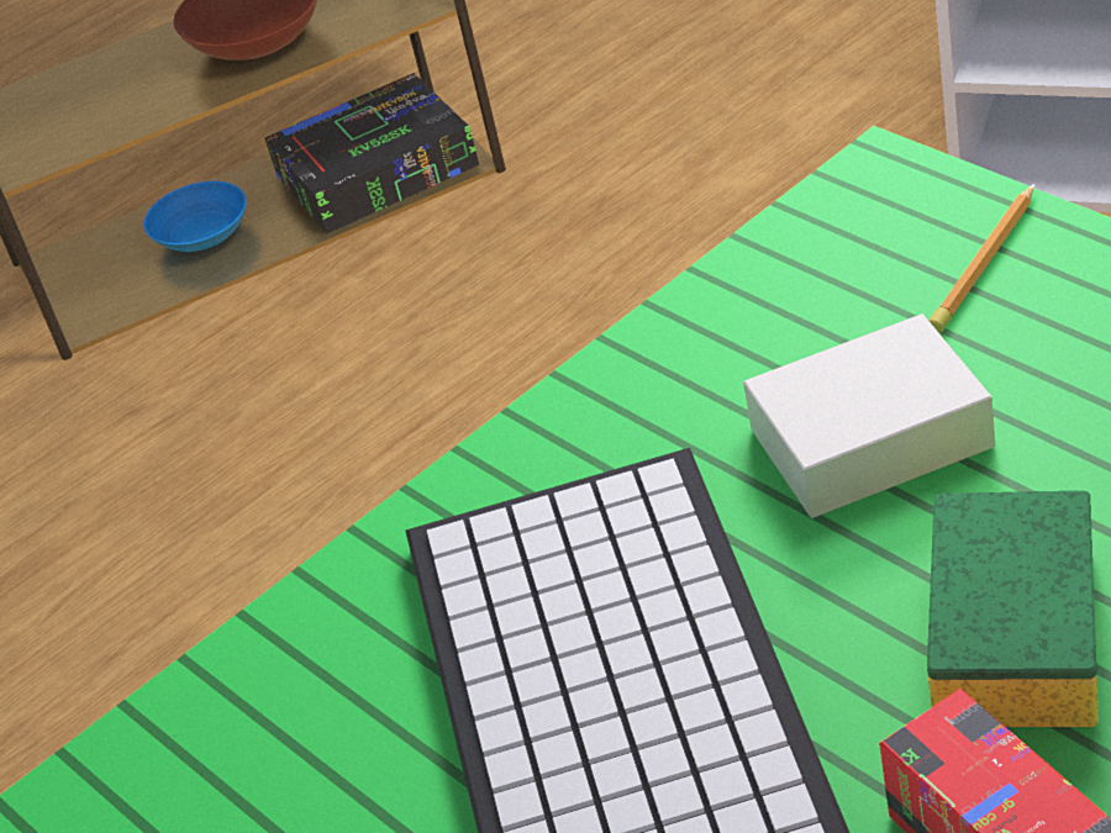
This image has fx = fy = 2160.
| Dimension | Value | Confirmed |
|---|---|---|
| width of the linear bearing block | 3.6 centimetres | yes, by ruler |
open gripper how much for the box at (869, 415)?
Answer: 9.4 centimetres.
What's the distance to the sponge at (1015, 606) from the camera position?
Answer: 82 centimetres.
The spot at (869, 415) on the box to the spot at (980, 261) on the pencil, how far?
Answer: 14.1 centimetres.
